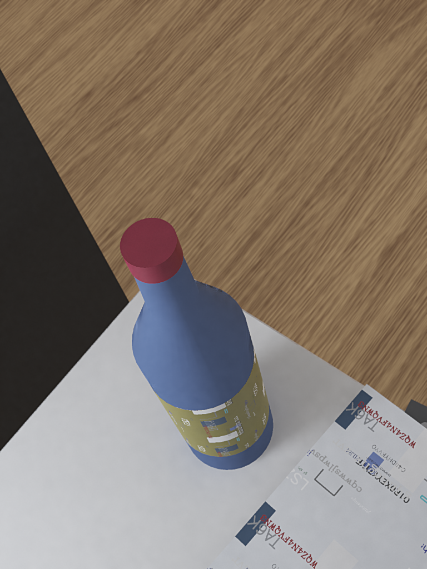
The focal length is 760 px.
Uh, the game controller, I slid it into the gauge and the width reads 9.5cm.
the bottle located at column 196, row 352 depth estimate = 45.3cm
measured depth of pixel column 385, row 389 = 151.5cm
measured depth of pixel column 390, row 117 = 183.4cm
